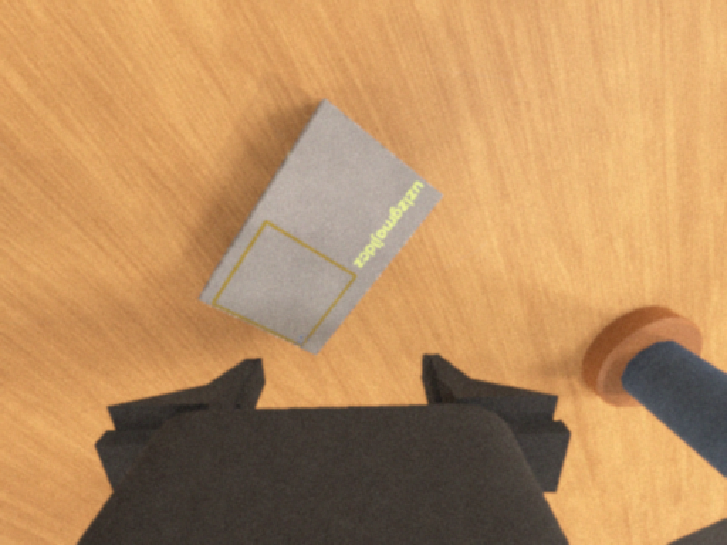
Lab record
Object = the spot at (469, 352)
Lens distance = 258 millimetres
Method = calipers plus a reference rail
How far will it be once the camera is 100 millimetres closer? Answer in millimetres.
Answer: It works out to 158 millimetres.
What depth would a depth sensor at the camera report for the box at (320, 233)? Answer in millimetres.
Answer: That's 160 millimetres.
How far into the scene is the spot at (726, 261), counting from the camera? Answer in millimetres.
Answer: The depth is 261 millimetres.
